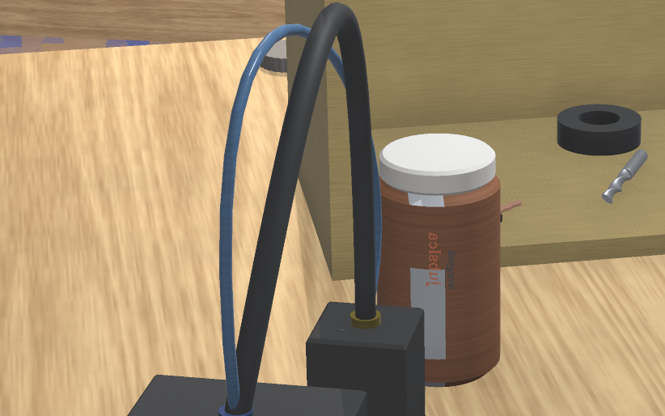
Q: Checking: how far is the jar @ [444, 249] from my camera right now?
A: 125.9 centimeters
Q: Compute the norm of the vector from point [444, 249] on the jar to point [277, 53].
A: 64.7 centimeters
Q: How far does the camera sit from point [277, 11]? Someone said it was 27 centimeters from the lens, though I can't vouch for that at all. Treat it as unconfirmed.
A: 409.1 centimeters
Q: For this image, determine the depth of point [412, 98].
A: 167.8 centimeters
